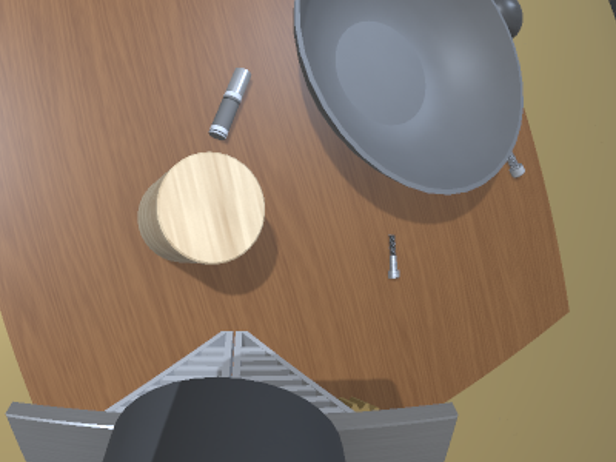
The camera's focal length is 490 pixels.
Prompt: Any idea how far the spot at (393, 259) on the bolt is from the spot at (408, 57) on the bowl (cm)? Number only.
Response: 14.6

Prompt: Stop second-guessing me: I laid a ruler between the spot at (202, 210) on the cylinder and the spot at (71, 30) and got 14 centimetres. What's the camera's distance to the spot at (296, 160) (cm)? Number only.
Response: 29.7

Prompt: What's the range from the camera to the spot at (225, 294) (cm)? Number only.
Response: 27.3

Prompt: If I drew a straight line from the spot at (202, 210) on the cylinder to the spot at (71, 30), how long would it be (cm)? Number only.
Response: 14

